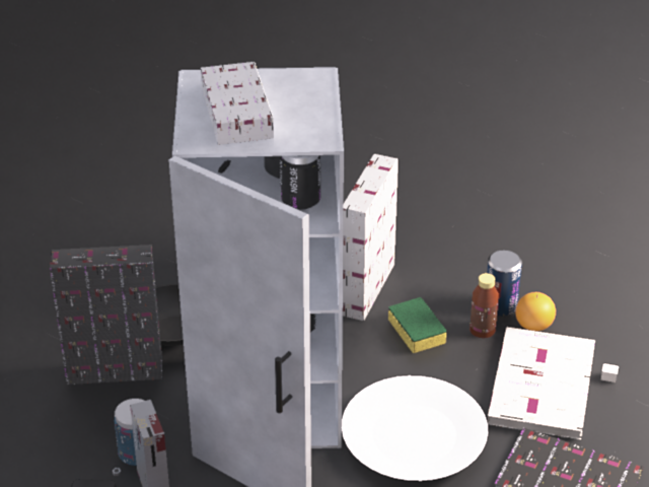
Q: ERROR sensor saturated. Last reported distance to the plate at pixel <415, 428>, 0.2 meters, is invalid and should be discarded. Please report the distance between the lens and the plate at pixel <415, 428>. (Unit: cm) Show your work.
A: True span ≈ 26.2 cm
Endpoints: (342, 428), (487, 428)
Span in the image = 487 − 342 = 145 px
Focal length ≈ 1500 px
Distance = focal length × true span ÷ span in the image = 1500 × 26.2 ÷ 145 = 271.0 cm
